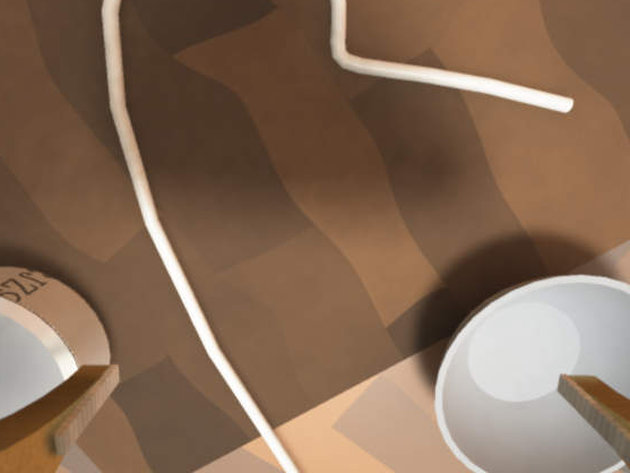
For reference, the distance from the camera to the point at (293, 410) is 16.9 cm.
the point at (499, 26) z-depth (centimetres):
13.2
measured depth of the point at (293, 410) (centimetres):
16.9
